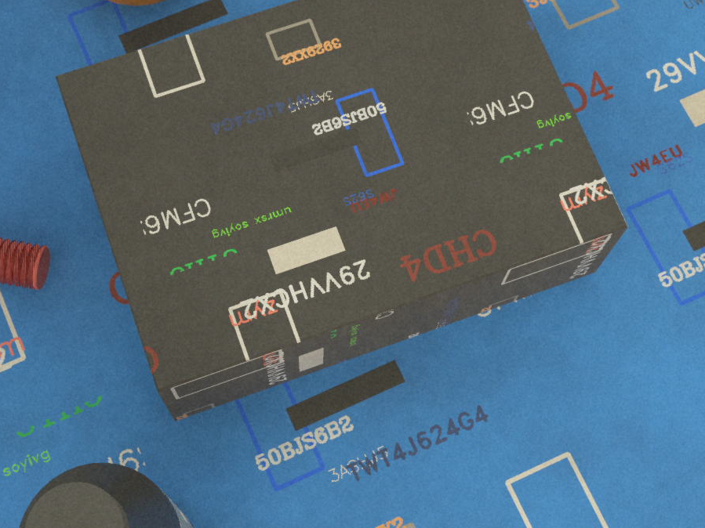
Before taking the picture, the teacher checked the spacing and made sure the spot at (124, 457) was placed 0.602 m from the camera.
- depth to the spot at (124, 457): 0.602 m.
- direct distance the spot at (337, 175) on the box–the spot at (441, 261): 0.062 m.
